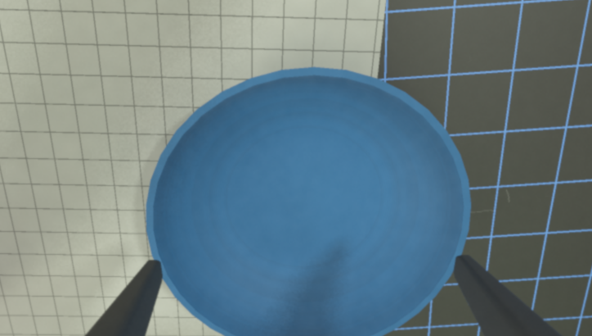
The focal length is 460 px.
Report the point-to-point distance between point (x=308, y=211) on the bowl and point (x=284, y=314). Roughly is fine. 5 centimeters.
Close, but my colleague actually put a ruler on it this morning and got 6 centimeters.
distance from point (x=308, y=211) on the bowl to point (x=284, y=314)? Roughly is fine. 6 centimeters.
